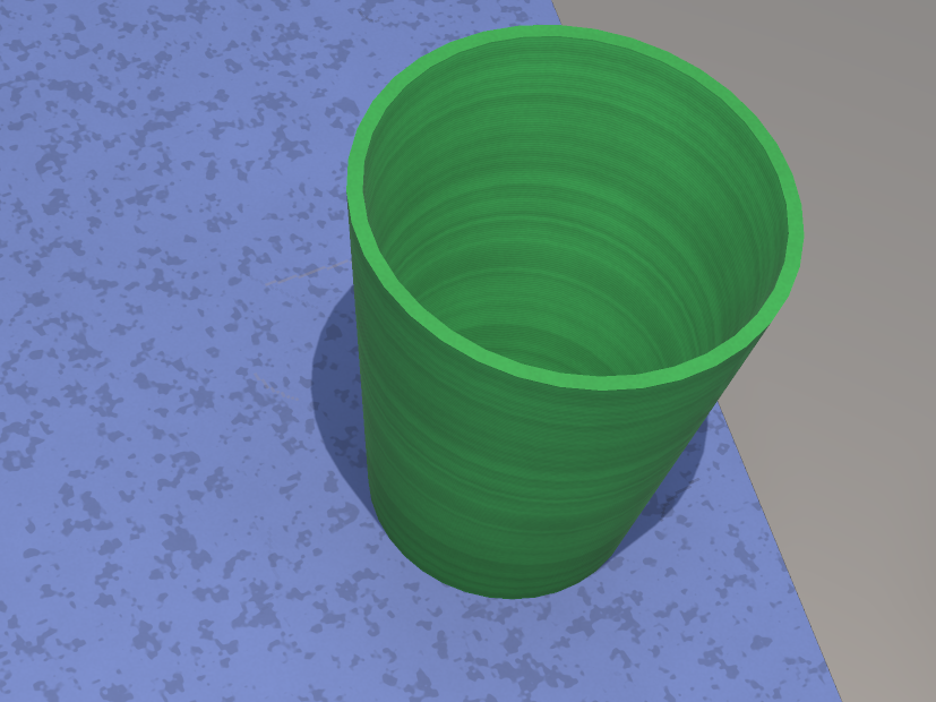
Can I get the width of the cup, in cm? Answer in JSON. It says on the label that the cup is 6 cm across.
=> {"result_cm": 6}
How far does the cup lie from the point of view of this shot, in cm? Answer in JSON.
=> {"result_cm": 34}
